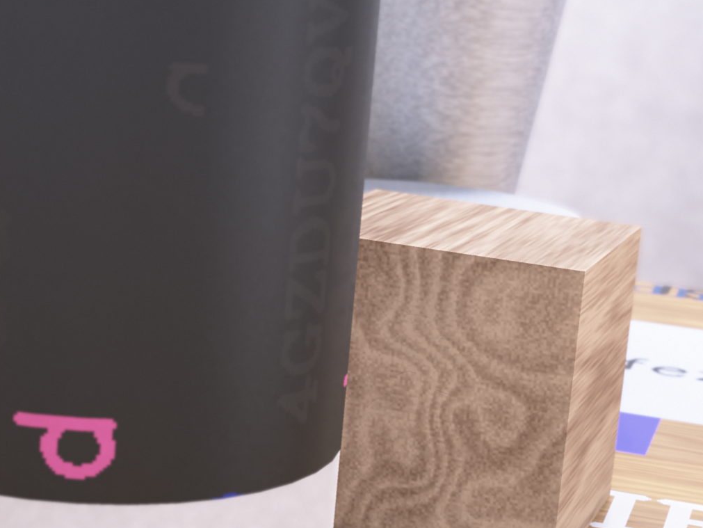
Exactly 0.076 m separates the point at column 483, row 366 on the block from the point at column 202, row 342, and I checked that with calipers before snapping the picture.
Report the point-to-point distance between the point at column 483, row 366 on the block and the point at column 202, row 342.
0.076 m
